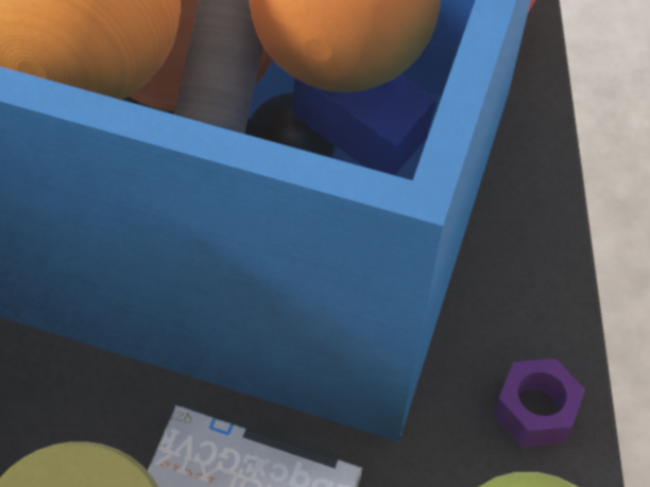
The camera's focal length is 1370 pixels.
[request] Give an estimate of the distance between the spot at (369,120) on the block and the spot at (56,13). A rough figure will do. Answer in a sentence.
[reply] The distance is about 15 cm.
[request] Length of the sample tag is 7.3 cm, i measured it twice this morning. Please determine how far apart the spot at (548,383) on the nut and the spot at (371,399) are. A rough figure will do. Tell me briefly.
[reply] Straight line: 8 cm.
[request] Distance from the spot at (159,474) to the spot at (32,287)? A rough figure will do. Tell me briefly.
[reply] Estimated: 10 cm.
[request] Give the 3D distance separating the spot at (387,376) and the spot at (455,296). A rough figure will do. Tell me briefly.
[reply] Estimated: 10 cm.
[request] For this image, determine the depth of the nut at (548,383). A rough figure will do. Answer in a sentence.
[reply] It's about 60 cm away.
